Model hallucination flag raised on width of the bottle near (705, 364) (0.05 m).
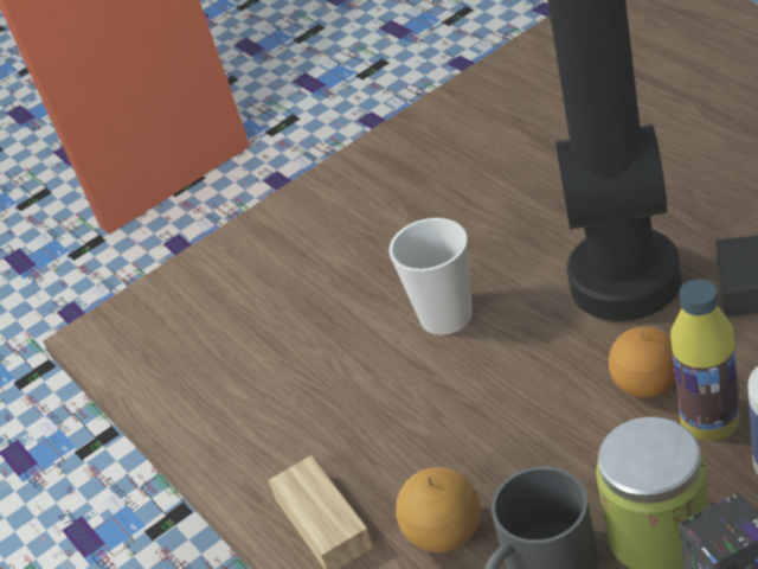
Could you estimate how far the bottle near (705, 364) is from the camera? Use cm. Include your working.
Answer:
Actual size ≈ 5.1 cm
Opposite edges: (674, 363), (735, 356)
Apparent size = √((735 - 674)² + (363 - 356)²) = 61 px
Focal length ≈ 1420 px
Depth = focal length · actual size / apparent size = 1420 · 5.1 / 61 = 118.7 cm
